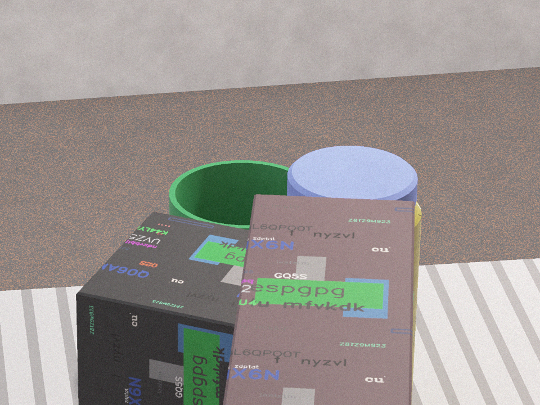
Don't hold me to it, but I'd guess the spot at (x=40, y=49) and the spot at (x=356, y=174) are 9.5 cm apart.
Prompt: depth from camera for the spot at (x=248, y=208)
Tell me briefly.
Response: I'd say 125 cm.

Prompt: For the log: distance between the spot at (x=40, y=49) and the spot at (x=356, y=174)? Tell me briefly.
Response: Close to 242.1 cm.

